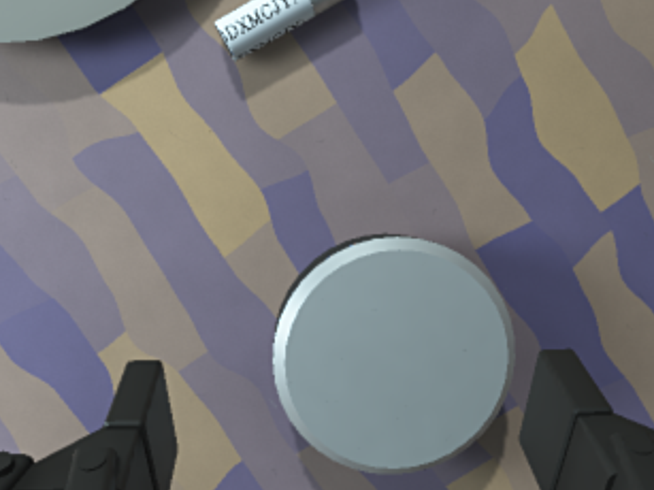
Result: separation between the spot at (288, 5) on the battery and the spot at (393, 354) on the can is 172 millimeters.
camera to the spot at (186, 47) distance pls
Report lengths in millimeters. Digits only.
317
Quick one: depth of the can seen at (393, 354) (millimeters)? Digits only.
284
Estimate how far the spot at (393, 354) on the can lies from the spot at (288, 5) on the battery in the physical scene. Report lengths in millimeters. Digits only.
172
